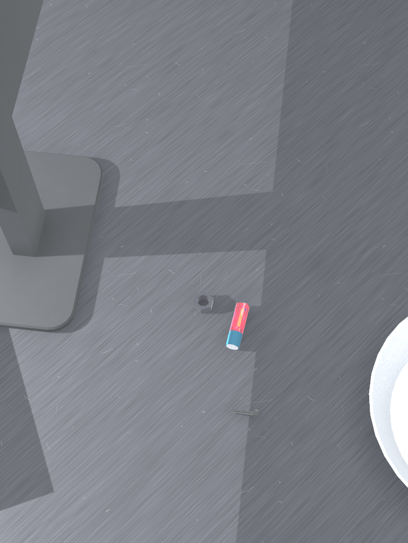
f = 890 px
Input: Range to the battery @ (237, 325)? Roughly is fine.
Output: Its depth is about 92 cm.
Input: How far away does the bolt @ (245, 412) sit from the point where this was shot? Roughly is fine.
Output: It's 89 cm away.
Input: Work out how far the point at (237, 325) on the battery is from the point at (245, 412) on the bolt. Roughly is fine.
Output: 9 cm
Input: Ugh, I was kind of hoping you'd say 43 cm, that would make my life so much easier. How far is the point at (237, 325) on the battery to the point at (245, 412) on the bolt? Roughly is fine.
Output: About 9 cm apart.
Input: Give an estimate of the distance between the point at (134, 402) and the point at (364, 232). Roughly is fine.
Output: Looks like 32 cm.
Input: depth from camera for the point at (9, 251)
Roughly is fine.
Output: About 97 cm.
